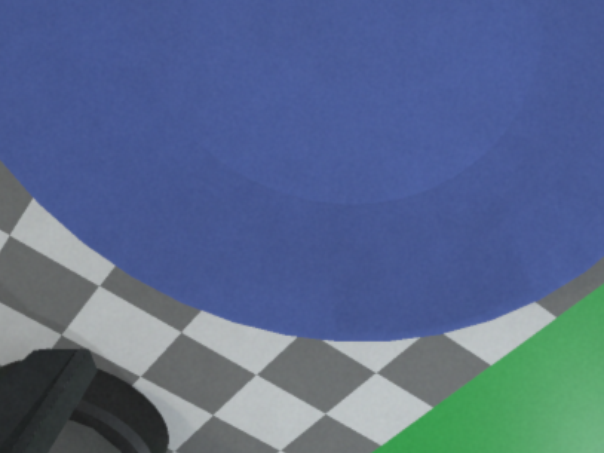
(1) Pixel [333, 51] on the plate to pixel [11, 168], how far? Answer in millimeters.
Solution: 110 millimeters
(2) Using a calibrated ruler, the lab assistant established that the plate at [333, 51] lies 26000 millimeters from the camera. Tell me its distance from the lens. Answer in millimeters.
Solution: Roughly 203 millimeters. The 26000 millimeters figure must have the wrong number or unit.
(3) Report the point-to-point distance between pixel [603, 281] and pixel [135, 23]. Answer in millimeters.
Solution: 188 millimeters
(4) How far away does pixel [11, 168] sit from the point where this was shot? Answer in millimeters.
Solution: 229 millimeters
